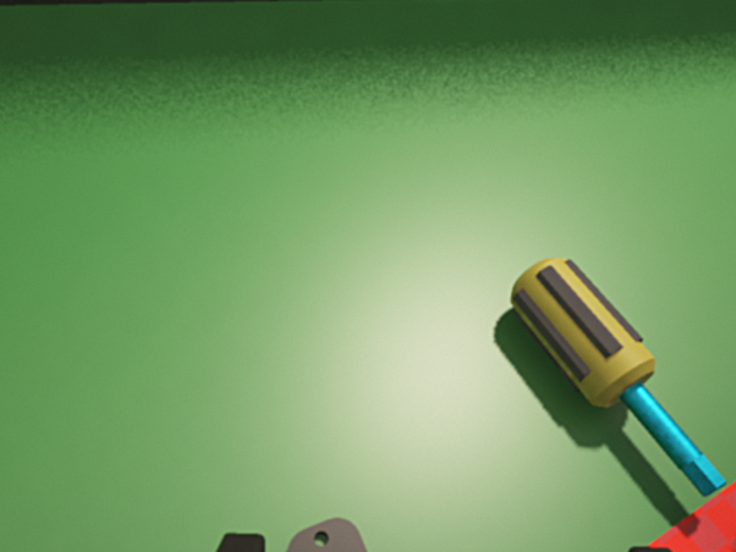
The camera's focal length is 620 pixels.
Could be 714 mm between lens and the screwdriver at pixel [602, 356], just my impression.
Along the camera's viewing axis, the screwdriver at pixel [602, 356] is 195 mm out.
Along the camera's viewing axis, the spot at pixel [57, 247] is 222 mm out.
